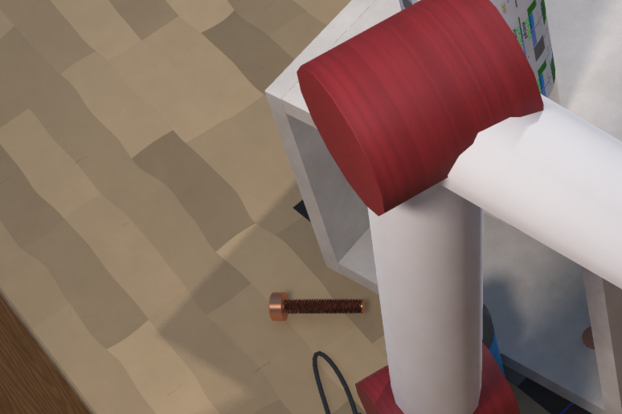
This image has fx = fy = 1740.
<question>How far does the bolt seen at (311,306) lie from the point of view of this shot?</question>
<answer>136 cm, roughly.</answer>
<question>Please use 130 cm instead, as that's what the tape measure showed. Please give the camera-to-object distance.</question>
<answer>The camera is 130 cm from the bolt seen at (311,306).</answer>
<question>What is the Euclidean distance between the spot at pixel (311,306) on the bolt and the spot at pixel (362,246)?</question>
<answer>It comes to 6.3 cm.</answer>
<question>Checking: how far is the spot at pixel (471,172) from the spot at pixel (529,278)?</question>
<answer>Straight line: 59.7 cm.</answer>
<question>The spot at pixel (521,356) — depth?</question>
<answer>Depth: 123.3 cm.</answer>
